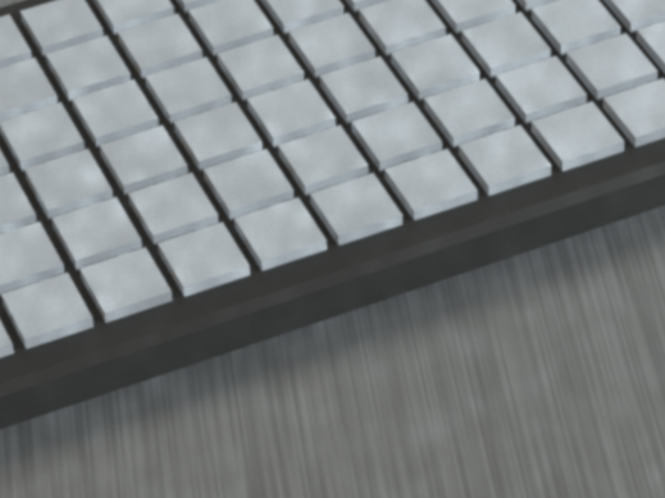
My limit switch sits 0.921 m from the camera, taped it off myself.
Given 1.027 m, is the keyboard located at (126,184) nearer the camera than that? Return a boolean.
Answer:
true
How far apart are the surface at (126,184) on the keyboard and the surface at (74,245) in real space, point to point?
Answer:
0.023 m
